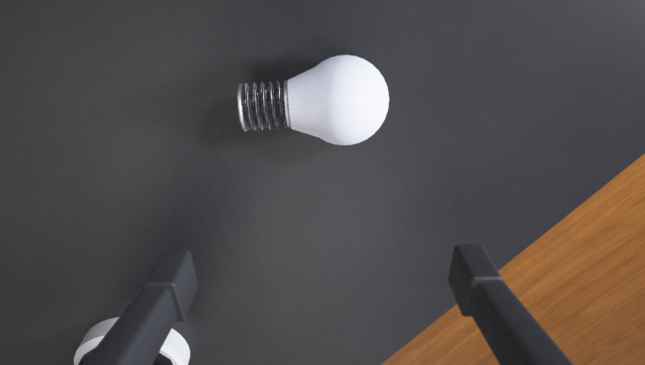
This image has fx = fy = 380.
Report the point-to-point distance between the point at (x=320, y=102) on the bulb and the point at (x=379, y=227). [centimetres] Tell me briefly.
About 12.7 cm.

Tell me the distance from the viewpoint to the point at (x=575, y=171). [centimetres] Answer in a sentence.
I'd estimate 26.4 cm.

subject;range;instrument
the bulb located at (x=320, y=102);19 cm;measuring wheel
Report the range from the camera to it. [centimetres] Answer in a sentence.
The camera is 19 cm from the bulb located at (x=320, y=102).

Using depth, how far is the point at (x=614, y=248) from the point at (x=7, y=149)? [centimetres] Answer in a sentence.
I get 160.4 cm.

